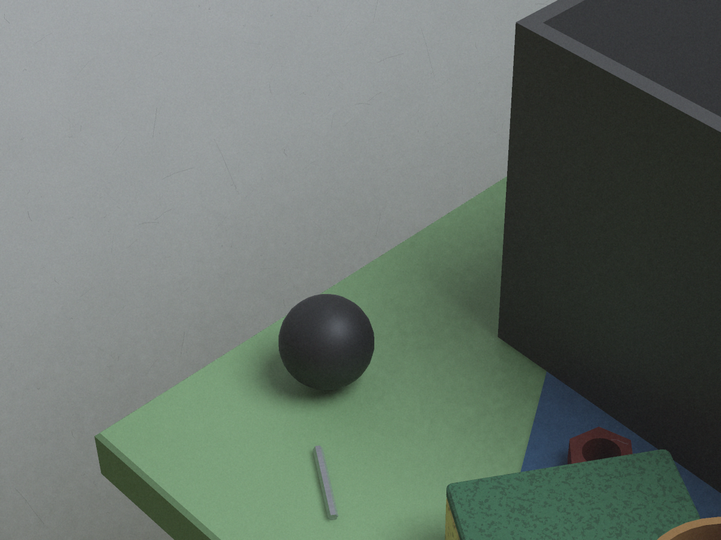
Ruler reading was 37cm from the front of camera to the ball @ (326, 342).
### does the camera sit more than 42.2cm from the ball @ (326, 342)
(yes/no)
No.

